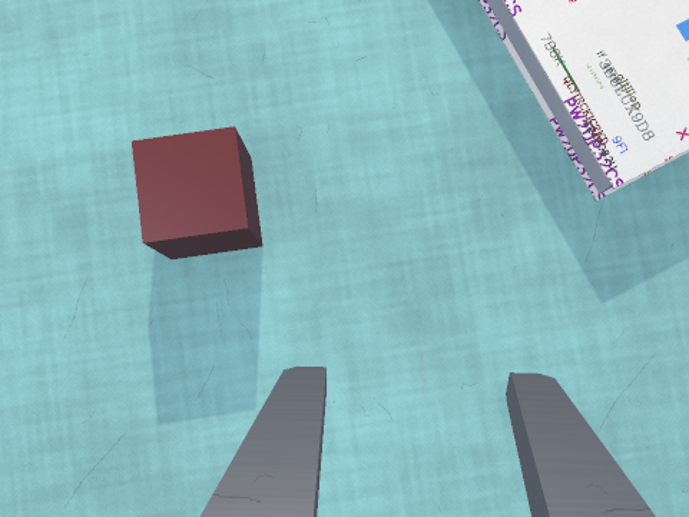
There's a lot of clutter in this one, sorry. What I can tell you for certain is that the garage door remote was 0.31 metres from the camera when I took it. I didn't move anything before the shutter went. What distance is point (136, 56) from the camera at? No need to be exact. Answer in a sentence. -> Along the camera's viewing axis, point (136, 56) is 0.24 metres out.
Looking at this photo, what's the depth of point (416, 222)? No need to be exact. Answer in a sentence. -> Point (416, 222) has a depth from the camera of 0.23 metres.
